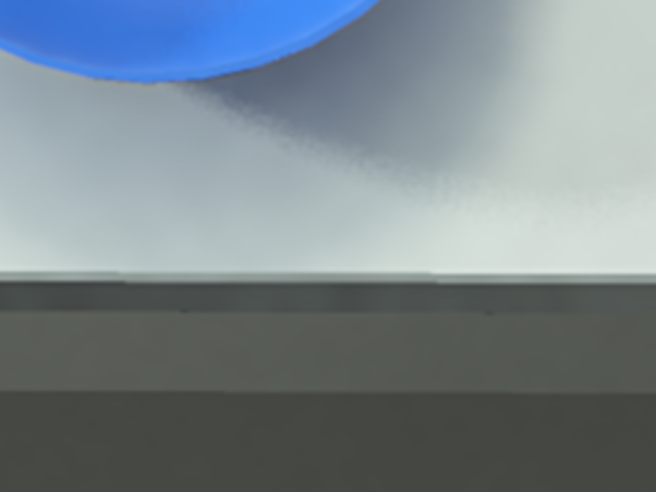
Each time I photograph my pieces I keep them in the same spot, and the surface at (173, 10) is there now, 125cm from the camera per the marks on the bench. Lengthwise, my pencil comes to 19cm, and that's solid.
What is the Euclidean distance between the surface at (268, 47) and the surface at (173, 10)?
3cm
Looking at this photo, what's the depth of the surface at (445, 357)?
The camera is 99cm from the surface at (445, 357).
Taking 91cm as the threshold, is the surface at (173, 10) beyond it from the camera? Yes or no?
yes
